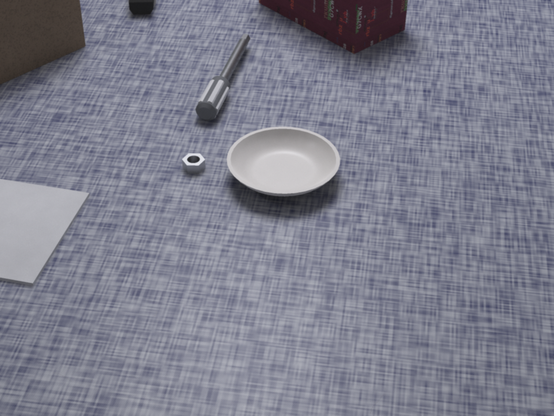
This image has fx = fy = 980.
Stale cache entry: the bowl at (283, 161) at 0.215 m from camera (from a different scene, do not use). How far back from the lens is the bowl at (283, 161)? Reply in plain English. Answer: I'd estimate 0.795 m.
